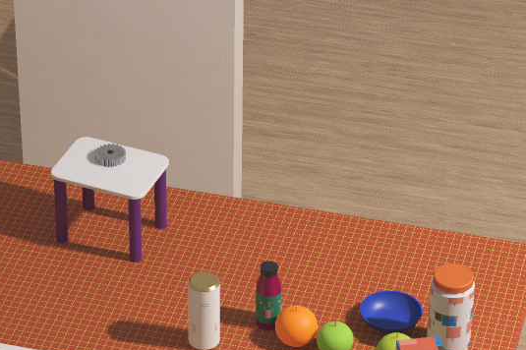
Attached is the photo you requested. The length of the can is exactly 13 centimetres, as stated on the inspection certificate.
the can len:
13 centimetres
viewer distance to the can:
374 centimetres
